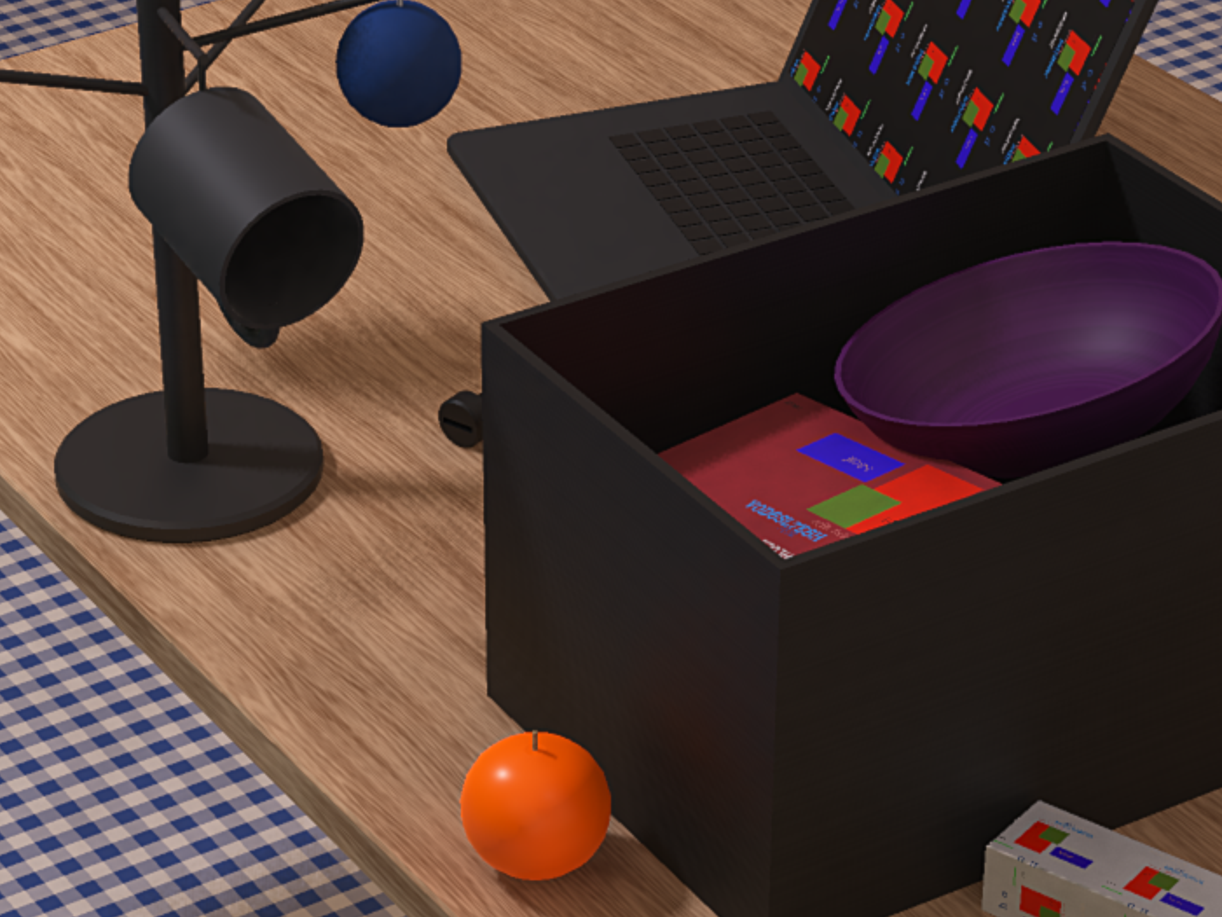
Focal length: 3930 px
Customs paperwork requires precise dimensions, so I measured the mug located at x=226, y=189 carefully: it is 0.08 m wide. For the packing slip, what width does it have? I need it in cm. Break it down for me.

True size = 8.0 cm (as stated)
No estimate is needed, so the answer is 8.0 cm.
